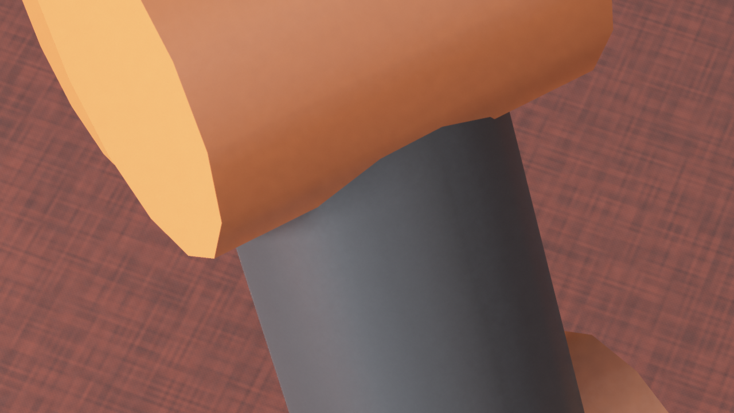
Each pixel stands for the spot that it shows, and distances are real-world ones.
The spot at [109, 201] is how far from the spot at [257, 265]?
As the crow flies, the spot at [257, 265] to the spot at [109, 201] is 13.8 inches.
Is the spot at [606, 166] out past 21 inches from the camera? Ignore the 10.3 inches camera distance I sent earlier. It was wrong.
Yes
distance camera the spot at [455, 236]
Measured from the camera, the spot at [455, 236] is 21.4 inches away.
